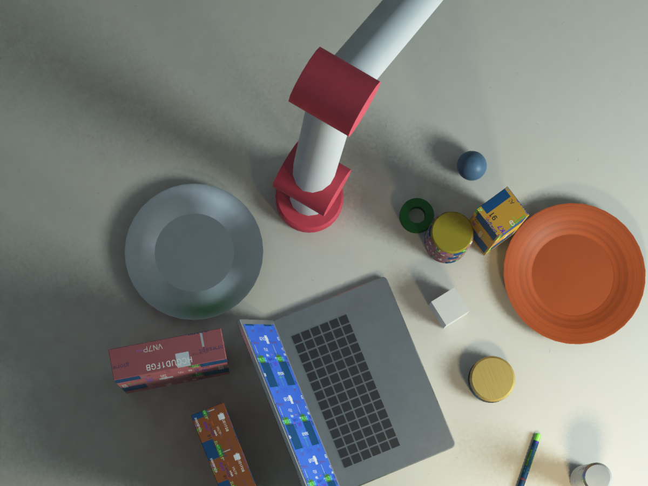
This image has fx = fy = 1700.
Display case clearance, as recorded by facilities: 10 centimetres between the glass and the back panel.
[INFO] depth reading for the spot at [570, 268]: 322 centimetres
